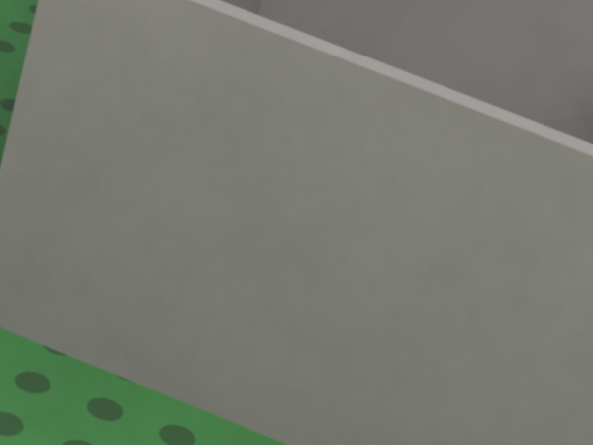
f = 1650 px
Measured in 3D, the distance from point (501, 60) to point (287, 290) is 0.392 metres.
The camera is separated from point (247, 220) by 0.647 metres.
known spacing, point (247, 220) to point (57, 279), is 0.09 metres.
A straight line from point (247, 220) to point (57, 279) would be 0.09 metres long.
